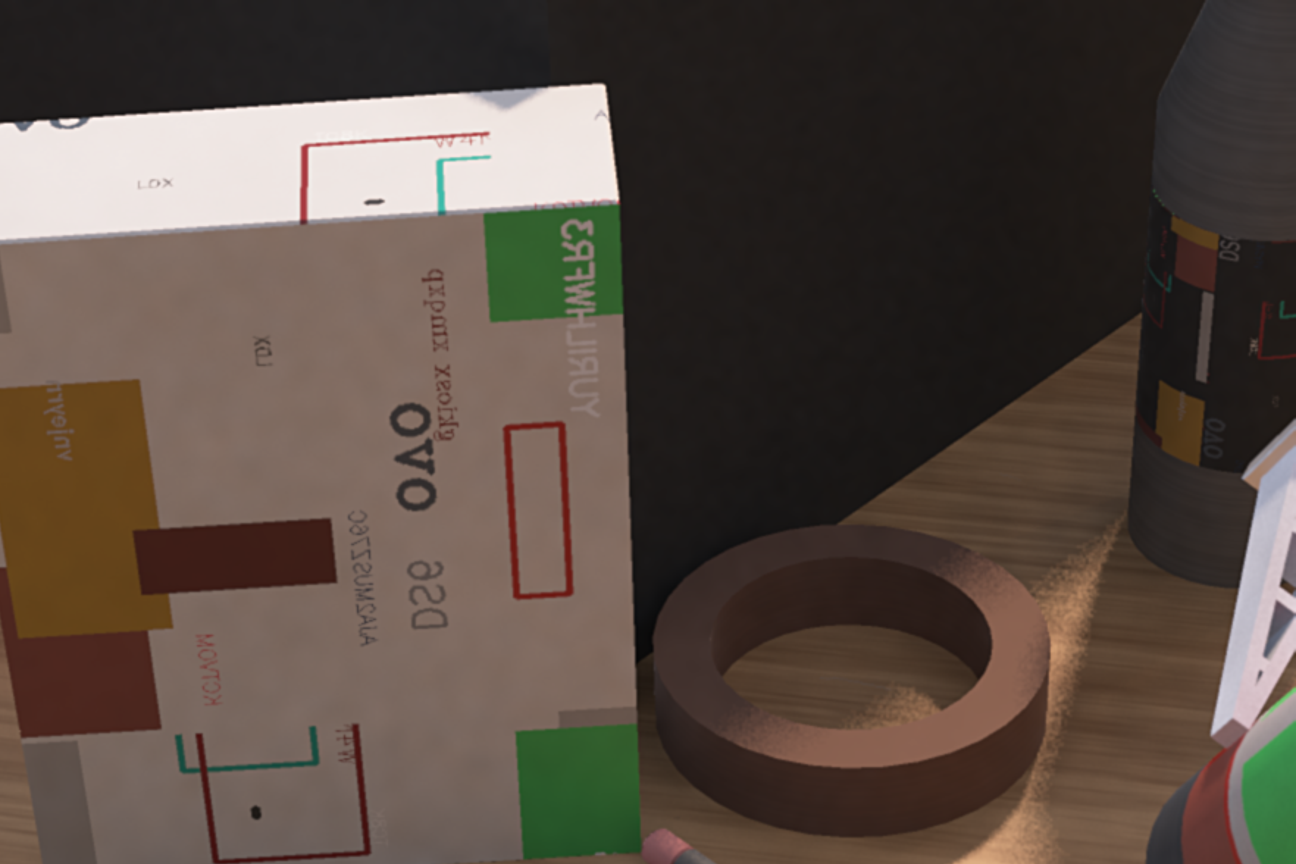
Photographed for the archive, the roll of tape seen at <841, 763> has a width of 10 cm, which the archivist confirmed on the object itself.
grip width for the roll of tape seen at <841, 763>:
10 cm
